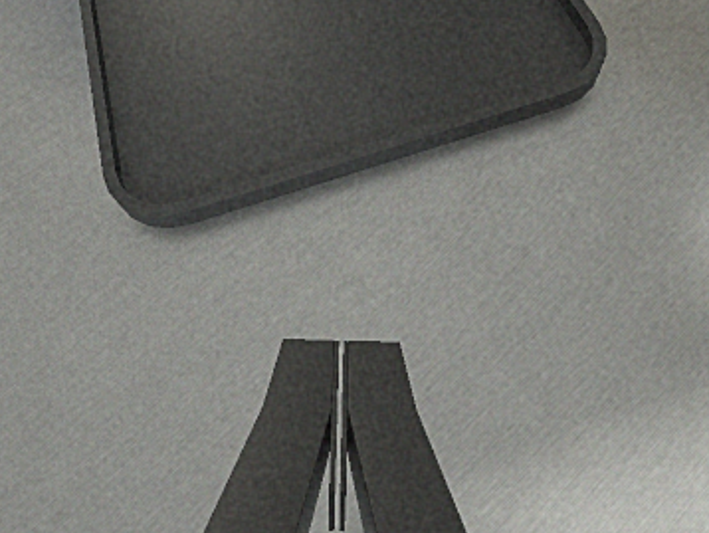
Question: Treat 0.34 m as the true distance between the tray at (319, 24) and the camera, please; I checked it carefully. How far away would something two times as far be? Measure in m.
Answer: 0.68

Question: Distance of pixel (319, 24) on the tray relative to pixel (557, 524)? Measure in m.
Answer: 0.263

